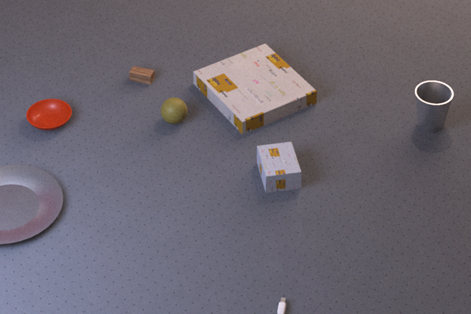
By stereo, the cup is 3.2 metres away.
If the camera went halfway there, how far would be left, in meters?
1.6 metres
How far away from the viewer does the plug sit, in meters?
approx. 2.8 metres
